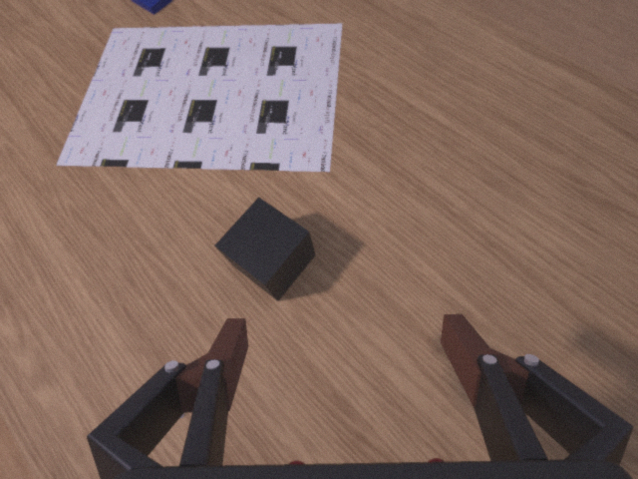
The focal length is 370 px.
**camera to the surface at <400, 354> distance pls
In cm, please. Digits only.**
29.4

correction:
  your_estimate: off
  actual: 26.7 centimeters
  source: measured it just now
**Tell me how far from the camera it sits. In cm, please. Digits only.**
26.7

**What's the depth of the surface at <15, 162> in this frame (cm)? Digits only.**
36.8

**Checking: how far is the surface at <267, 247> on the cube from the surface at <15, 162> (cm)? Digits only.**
30.2

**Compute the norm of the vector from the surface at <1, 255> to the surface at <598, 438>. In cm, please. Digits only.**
42.6

